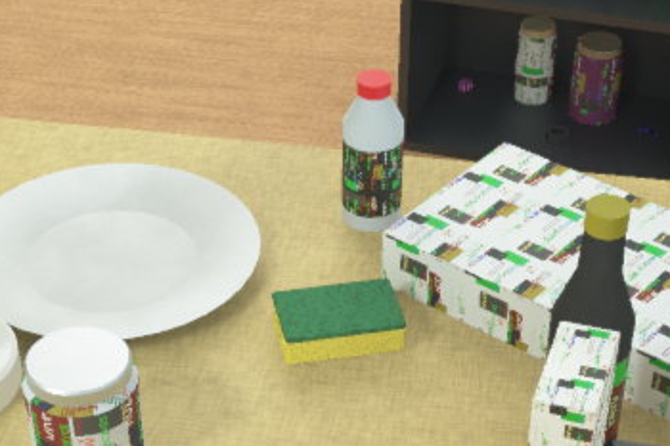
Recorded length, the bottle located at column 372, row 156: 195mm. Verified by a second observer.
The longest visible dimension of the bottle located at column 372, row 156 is 195mm.
